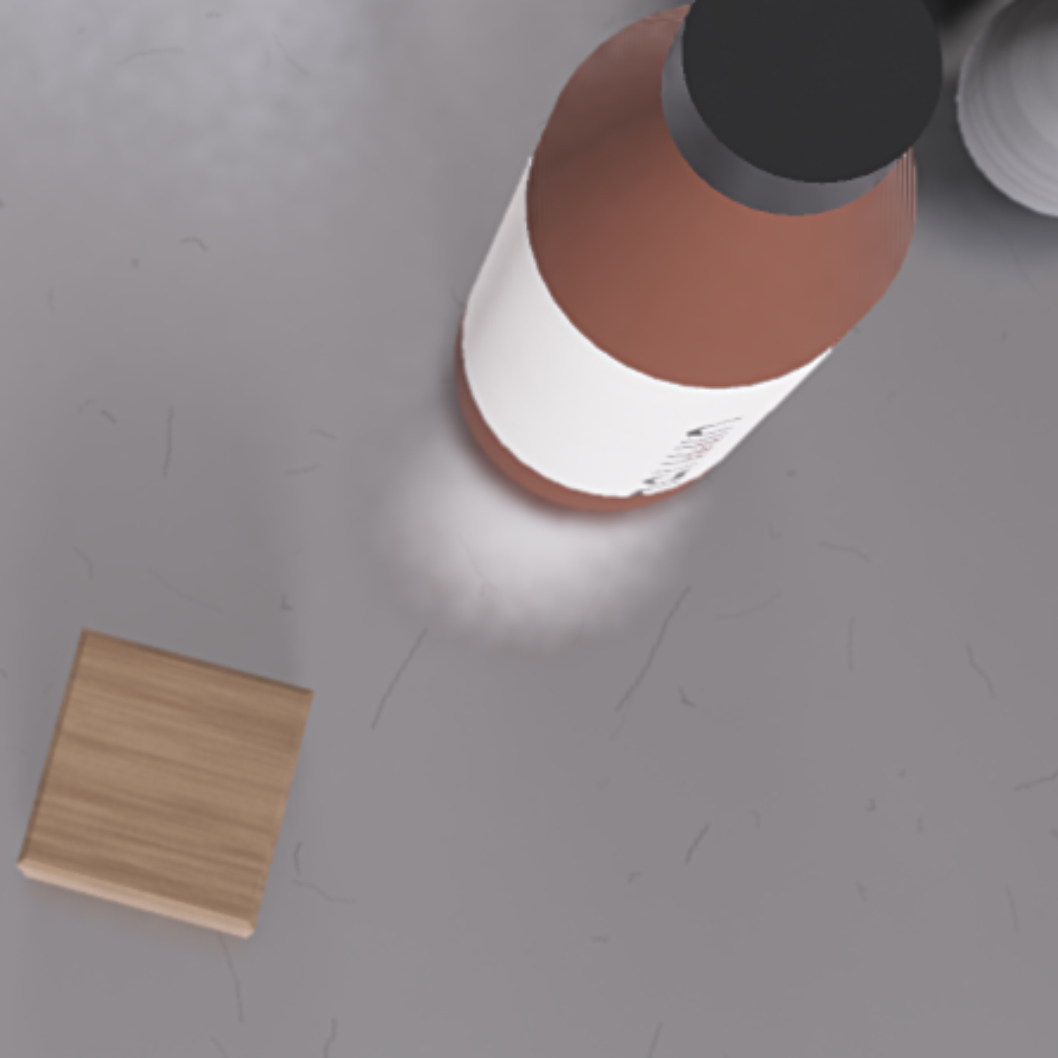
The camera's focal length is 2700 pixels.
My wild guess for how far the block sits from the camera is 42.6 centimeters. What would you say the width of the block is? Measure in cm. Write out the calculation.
Distance ≈ 40.2 cm
Endpoints: (47, 750), (281, 814)
Span in pixels = √((281 − 47)² + (814 − 750)²) = 243 px
True span = distance × span in pixels ÷ focal length = 40.2 × 243 ÷ 2700 = 3.6 cm
